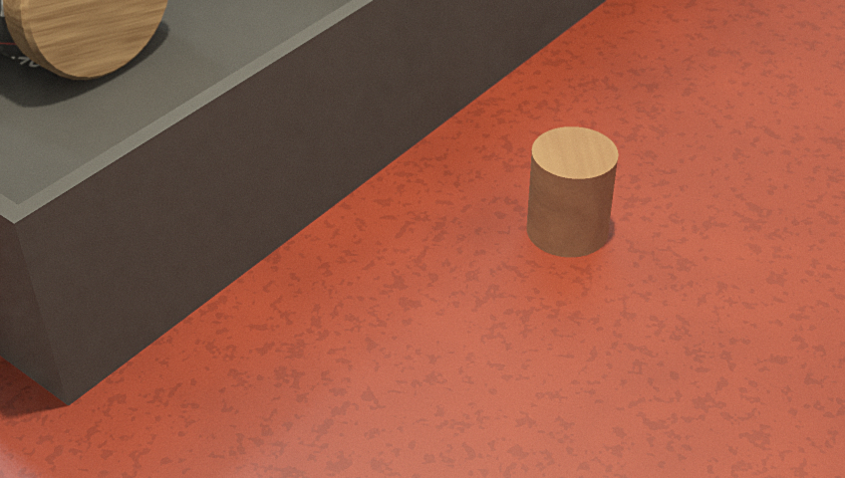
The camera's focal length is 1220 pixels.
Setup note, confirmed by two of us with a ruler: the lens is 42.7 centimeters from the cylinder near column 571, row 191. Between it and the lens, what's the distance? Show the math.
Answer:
Distance ~ 42.7 cm, as given
There's nothing to calculate: the depth is 42.7 cm.
